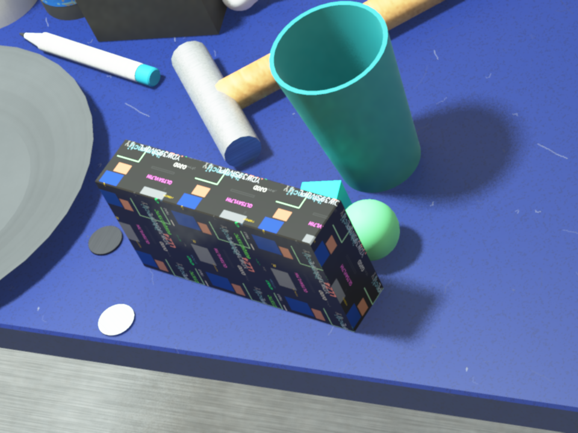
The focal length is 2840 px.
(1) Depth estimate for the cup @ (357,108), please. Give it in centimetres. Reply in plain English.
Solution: Seen from the camera, the cup @ (357,108) lies at a depth of 180 cm.
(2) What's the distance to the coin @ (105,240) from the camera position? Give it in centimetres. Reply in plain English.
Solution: Along the camera's viewing axis, the coin @ (105,240) is 192 cm out.
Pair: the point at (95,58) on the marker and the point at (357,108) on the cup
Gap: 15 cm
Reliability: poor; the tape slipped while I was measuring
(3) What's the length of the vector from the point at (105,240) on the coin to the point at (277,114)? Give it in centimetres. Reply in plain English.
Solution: The Euclidean distance from the point at (105,240) on the coin to the point at (277,114) measures 15 cm.
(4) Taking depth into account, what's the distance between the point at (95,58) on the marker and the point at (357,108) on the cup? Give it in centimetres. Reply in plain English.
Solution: Measured in 3D, the distance from the point at (95,58) on the marker to the point at (357,108) on the cup is 29 cm.
